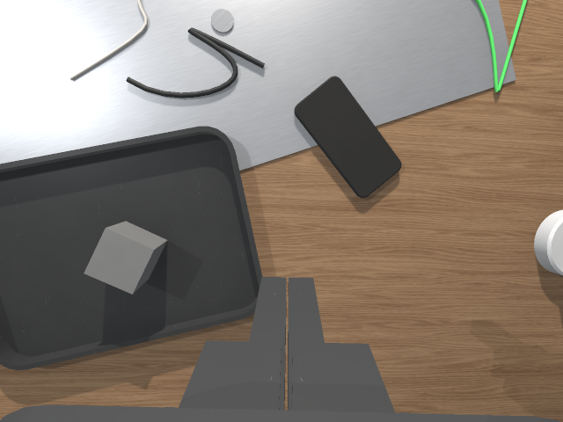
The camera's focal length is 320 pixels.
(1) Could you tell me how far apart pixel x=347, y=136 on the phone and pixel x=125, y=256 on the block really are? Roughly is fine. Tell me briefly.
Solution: My estimate is 0.28m.
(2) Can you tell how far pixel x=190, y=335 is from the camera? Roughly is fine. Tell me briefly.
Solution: 0.4m, roughly.
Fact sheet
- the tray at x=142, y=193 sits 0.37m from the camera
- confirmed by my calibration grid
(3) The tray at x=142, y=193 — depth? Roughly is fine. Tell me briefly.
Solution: The answer is 0.37m.
